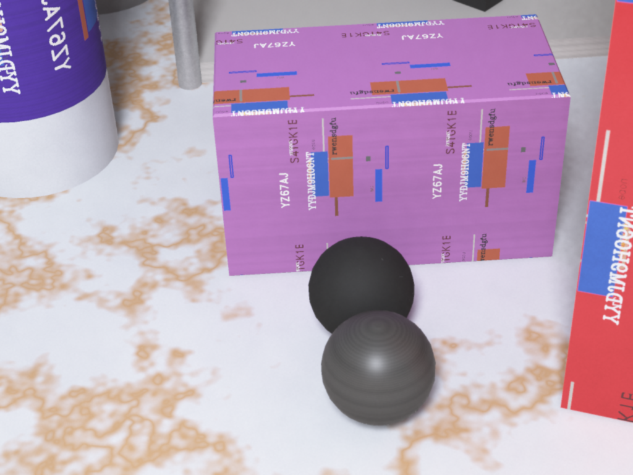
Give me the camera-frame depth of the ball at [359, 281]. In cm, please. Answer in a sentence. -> The depth is 42.7 cm.
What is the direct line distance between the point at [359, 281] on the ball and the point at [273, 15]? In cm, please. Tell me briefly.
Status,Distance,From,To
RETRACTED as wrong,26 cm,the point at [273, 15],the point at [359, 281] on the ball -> Just about 24.9 cm.
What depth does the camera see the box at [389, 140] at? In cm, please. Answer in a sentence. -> The depth is 44.8 cm.
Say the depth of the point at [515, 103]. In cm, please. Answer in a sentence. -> I'd estimate 44.1 cm.
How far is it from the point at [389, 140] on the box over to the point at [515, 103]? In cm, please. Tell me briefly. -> Looks like 4.9 cm.
